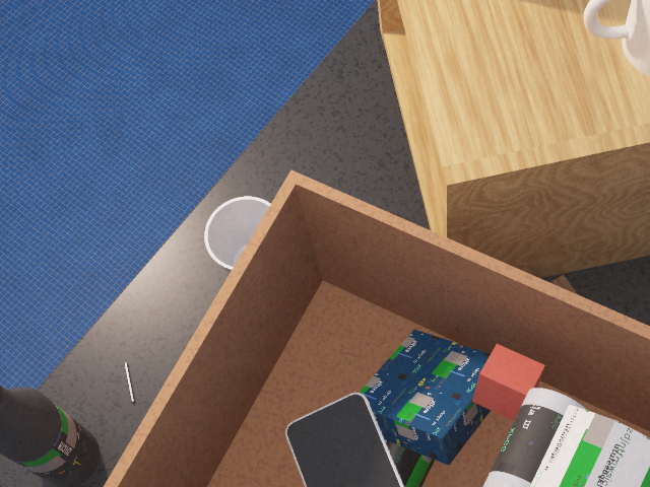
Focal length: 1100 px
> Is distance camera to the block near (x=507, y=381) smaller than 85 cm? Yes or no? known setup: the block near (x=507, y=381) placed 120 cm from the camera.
No
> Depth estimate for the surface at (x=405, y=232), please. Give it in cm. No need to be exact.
119 cm from the camera.
